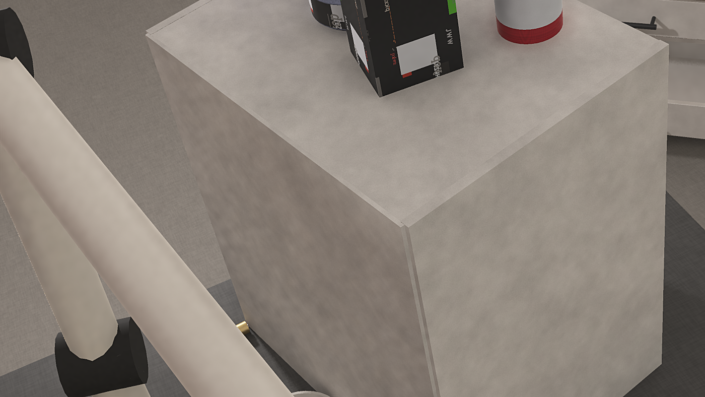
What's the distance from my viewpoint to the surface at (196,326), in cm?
73 cm
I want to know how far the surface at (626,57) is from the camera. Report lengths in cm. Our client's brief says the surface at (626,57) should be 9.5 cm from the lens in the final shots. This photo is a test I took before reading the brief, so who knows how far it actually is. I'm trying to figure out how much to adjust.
93.9 cm
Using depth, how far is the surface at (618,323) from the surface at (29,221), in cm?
54.9 cm
